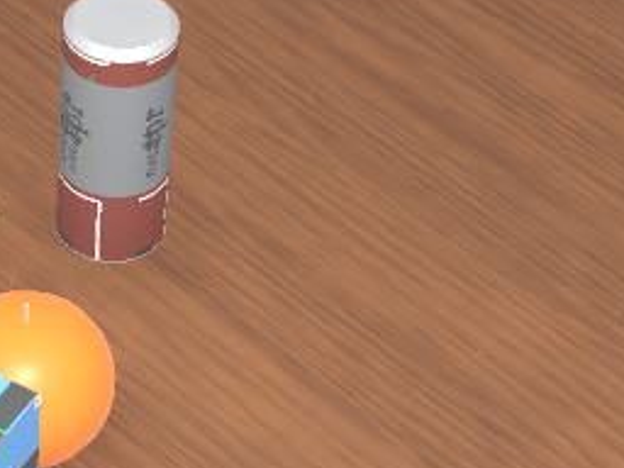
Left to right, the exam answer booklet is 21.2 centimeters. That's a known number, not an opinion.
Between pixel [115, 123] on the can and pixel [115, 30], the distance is 4.4 centimeters.
